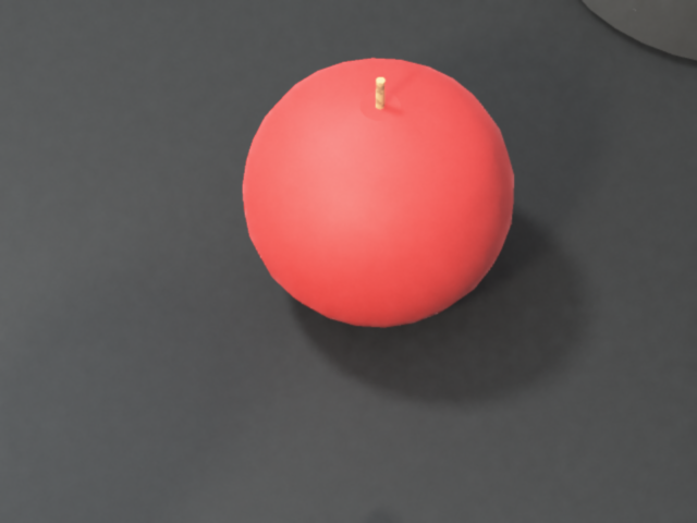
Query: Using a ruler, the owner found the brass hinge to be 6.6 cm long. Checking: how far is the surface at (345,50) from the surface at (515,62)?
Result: 5.8 cm
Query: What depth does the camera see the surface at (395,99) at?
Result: 51.8 cm
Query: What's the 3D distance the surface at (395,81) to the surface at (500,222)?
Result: 5 cm
